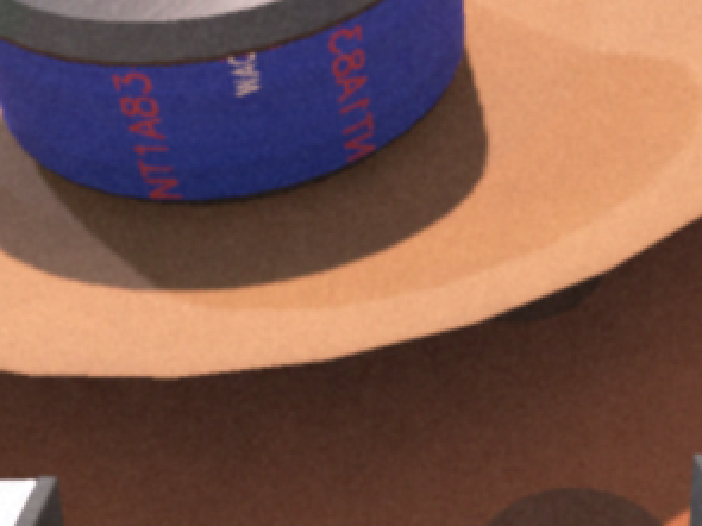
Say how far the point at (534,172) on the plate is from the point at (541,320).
About 2.6 cm.
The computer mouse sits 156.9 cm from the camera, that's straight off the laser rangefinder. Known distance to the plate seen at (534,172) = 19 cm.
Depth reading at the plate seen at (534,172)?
19 cm.
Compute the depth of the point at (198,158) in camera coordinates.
About 18.6 cm.
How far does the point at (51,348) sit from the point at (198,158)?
About 4.6 cm.
